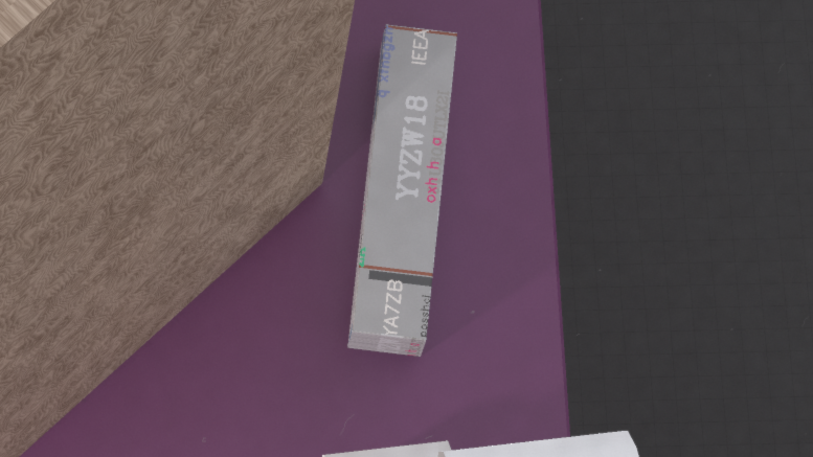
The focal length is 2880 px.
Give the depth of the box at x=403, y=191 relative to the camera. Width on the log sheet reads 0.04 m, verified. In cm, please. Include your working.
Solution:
Real size ≈ 4.0 cm, as given
Opposite edges: (365, 186), (440, 194)
Size in the image = √((440 − 365)² + (194 − 186)²) = 75 px
Depth = focal length × real size / size in the image = 2880 × 4.0 / 75 = 153.6 cm
